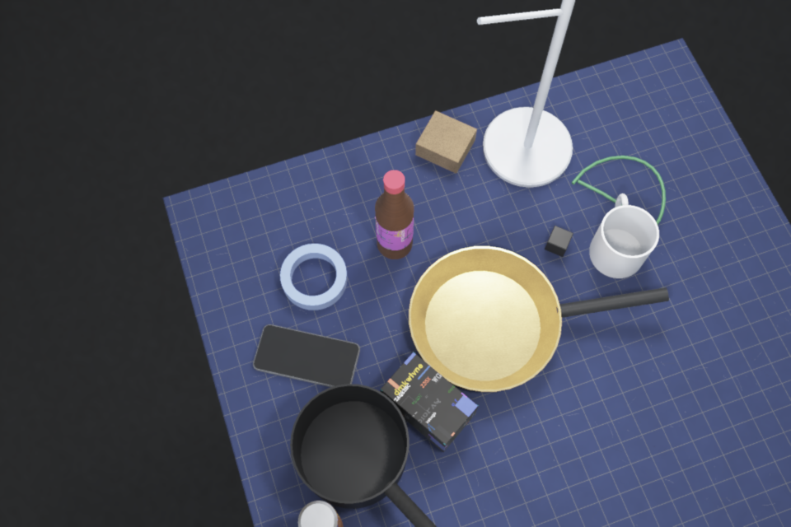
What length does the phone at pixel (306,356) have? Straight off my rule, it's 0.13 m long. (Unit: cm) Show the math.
True span = 13.0 cm (given)
Answer: 13.0 cm
